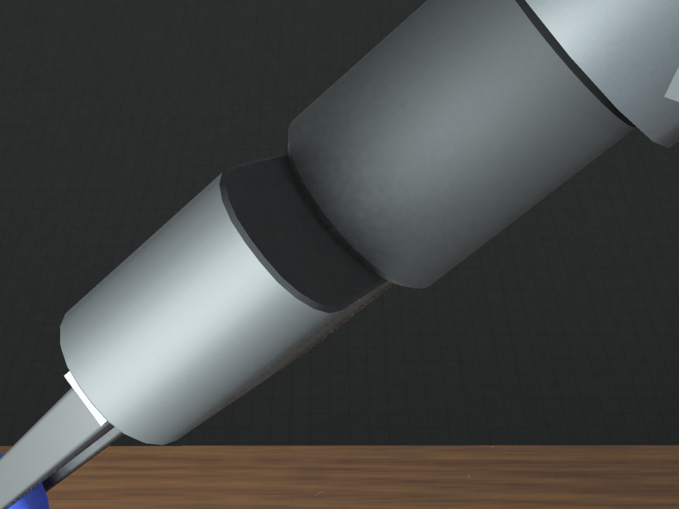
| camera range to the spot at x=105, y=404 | 273 millimetres |
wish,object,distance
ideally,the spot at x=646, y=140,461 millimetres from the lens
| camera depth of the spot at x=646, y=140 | 2938 millimetres |
